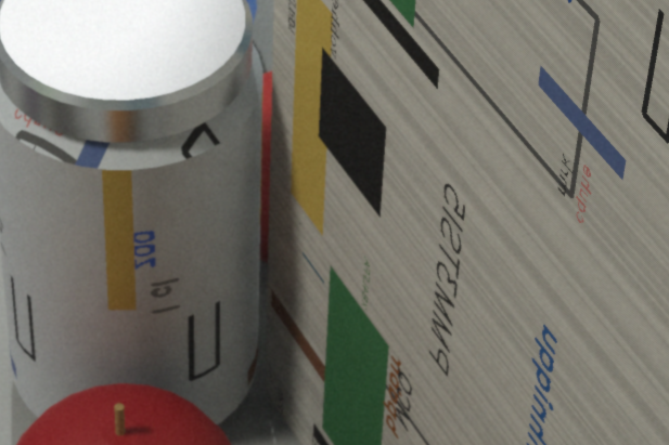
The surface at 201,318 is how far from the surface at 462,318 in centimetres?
11.9 centimetres
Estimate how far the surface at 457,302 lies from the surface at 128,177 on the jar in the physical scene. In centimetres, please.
10.1 centimetres
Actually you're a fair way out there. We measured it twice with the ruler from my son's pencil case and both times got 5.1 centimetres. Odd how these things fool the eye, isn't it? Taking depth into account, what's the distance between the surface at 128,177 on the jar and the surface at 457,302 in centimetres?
5.1 centimetres
